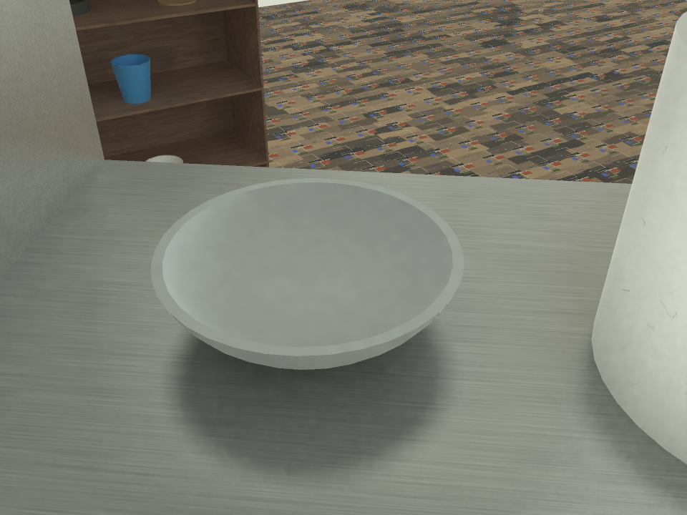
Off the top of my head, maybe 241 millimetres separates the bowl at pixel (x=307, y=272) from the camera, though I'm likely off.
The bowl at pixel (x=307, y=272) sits 206 millimetres from the camera.
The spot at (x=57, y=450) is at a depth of 155 millimetres.
